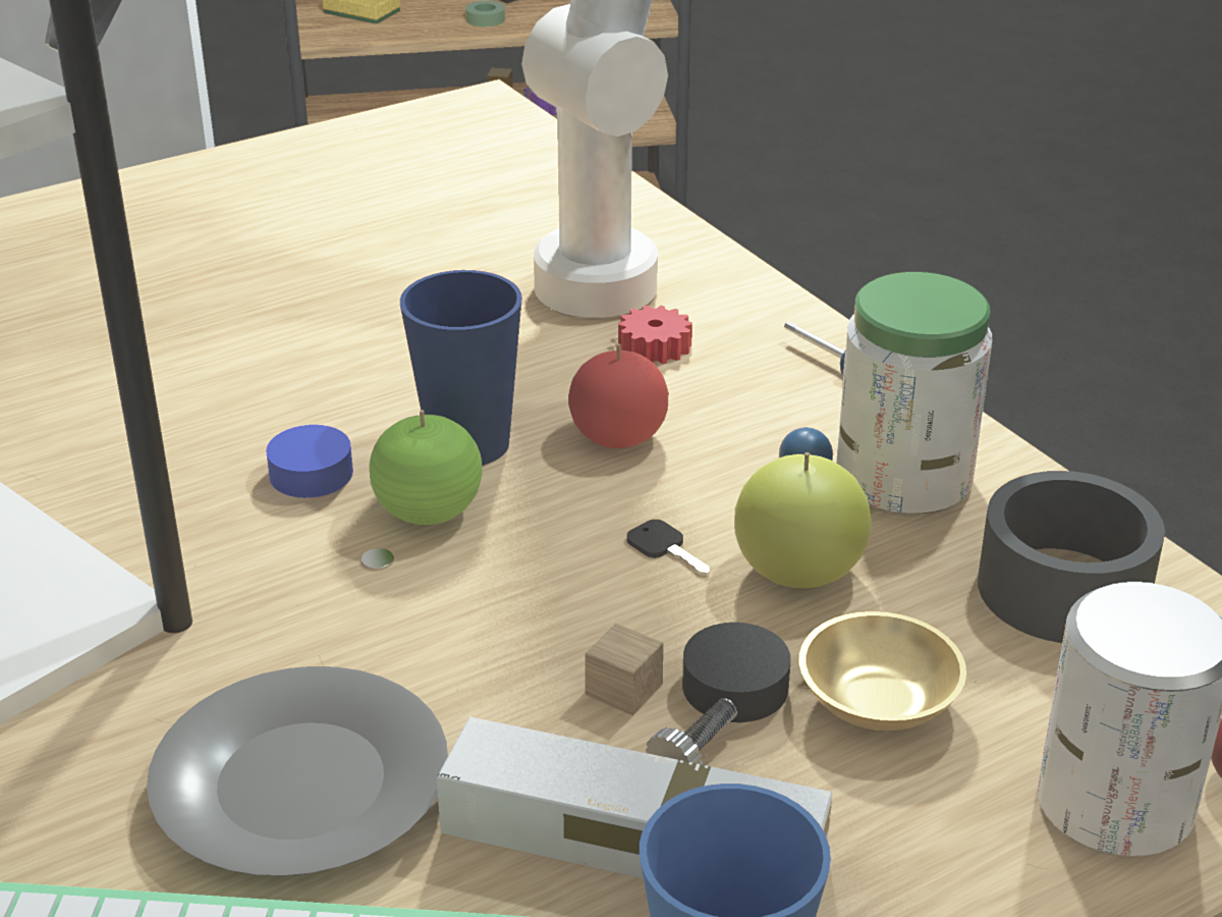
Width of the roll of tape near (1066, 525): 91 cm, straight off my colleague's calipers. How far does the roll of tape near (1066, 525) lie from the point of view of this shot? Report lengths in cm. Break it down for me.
91 cm can't be right, so I'll go by the picture.
Real size ≈ 9.1 cm
Endpoints: (983, 543), (1156, 571)
Size in pixels = sqrt((1156 - 983)^2 + (571 - 543)^2) = 175 px
Focal length ≈ 1840 px
Distance from the camera = focal length * real size / size in pixels = 1840 * 9.1 / 175 = 95.7 cm
